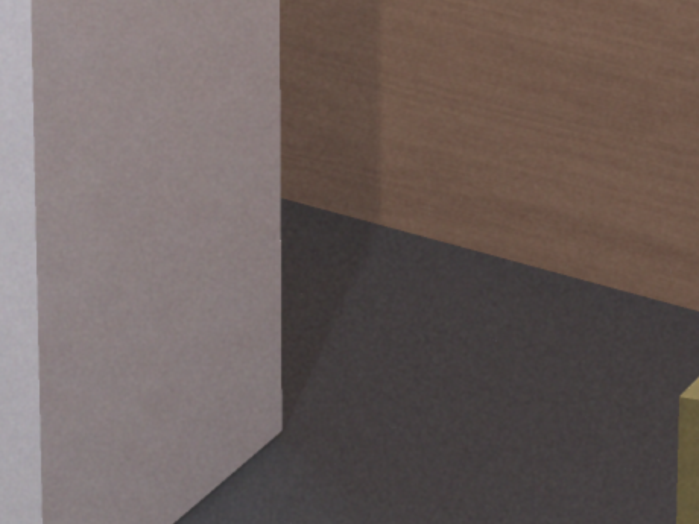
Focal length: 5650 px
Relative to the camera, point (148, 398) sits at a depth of 3.4 metres.
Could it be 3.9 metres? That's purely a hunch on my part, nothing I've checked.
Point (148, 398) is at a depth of 3.4 metres.
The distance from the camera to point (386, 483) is 3.53 metres.
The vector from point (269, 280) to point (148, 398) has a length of 0.17 metres.
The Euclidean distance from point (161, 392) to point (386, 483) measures 0.19 metres.
